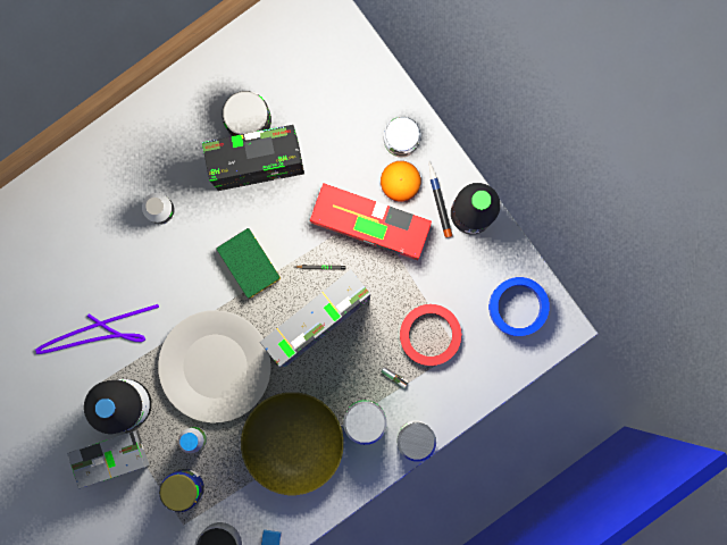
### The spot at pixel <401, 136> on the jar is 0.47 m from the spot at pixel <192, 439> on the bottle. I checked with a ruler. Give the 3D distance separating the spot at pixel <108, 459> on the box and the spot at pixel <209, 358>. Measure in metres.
~0.19 m

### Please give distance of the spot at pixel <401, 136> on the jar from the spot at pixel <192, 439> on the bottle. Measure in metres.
0.47 m

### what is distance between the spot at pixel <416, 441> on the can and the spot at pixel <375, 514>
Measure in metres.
~0.74 m

